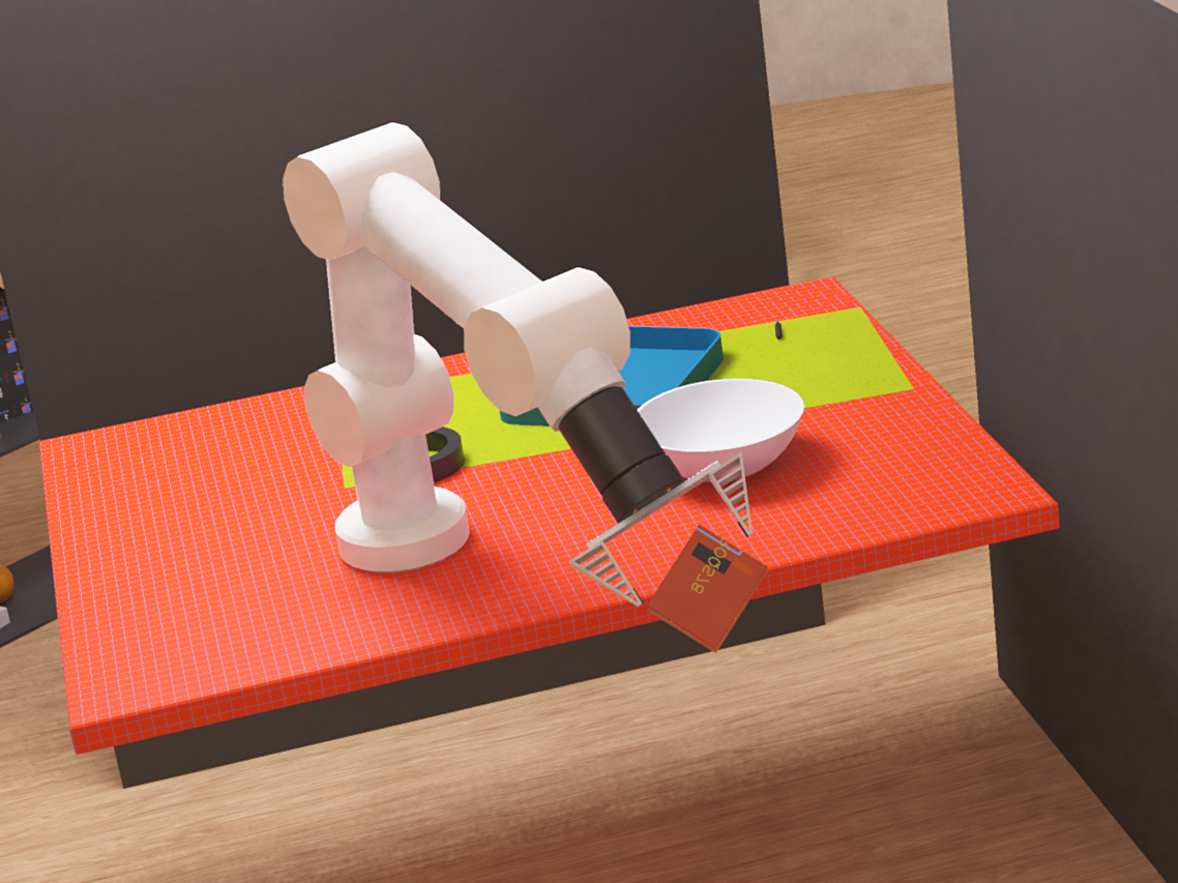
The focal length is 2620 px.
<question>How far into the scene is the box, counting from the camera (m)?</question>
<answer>about 2.24 metres</answer>
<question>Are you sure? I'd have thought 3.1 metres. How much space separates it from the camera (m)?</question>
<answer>about 2.24 metres</answer>
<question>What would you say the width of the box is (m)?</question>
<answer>about 0.07 metres</answer>
